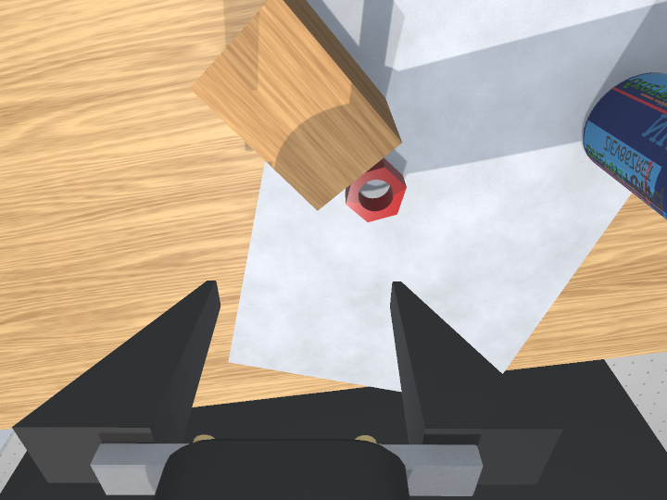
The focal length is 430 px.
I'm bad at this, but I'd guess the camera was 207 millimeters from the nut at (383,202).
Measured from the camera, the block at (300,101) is 208 millimeters away.
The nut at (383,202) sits 321 millimeters from the camera.
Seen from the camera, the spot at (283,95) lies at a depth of 207 millimeters.
